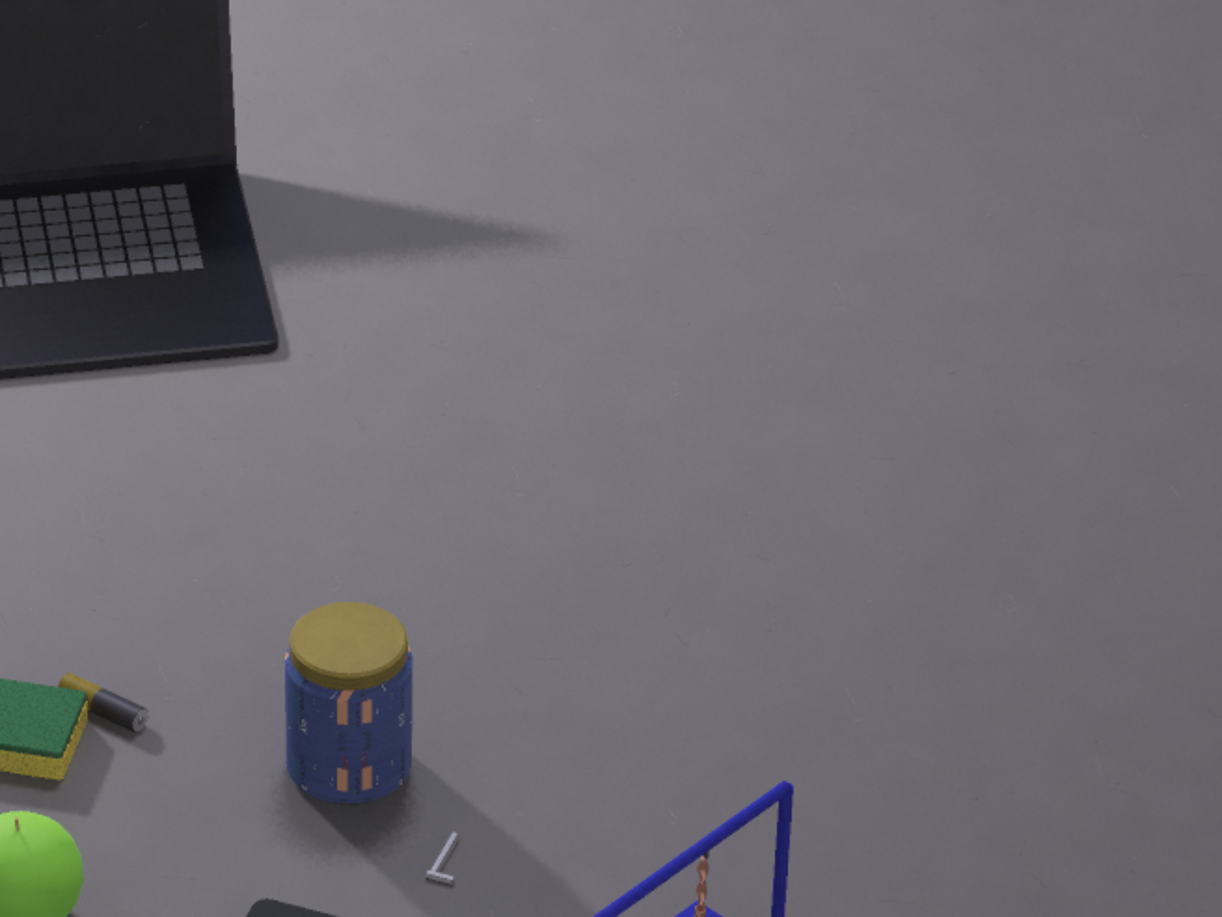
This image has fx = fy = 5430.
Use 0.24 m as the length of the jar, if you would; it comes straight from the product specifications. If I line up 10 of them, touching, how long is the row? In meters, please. 2.4 m.
